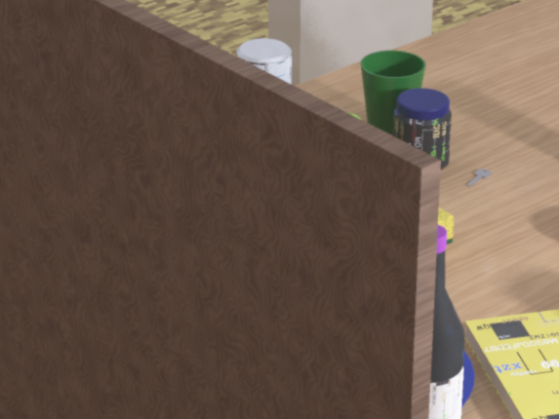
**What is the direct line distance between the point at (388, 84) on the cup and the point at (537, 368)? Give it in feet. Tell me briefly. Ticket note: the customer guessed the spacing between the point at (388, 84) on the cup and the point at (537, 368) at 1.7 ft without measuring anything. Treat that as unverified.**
It's about 2 ft.

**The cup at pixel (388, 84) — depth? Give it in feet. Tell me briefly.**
About 9.4 ft from the camera.

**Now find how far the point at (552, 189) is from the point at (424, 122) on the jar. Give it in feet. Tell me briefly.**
Around 0.6 ft.

